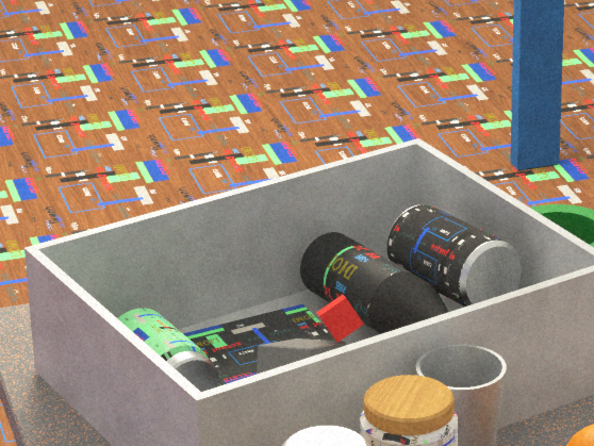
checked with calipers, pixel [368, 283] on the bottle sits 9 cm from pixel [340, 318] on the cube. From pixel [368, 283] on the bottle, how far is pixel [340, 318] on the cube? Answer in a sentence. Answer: Measured point to point, pixel [368, 283] on the bottle and pixel [340, 318] on the cube are 9 cm apart.
